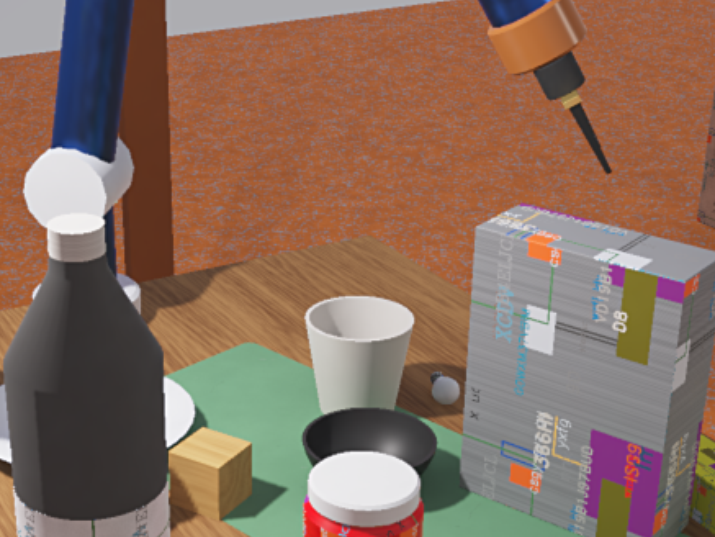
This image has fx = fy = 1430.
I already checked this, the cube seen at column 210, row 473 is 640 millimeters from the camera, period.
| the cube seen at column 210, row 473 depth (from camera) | 640 millimeters. |
